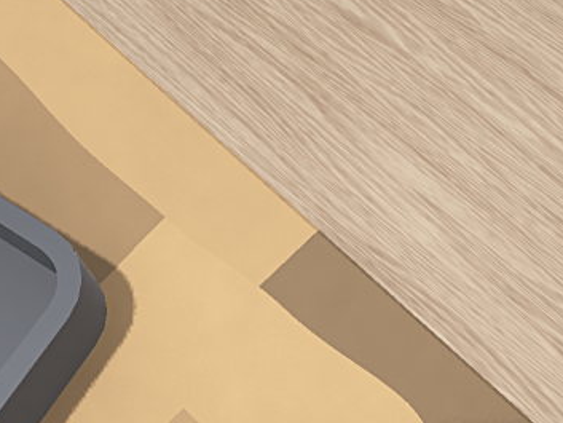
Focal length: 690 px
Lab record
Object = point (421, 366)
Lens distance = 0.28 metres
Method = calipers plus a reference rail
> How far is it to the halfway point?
0.14 metres
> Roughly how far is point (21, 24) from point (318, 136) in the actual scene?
0.829 metres
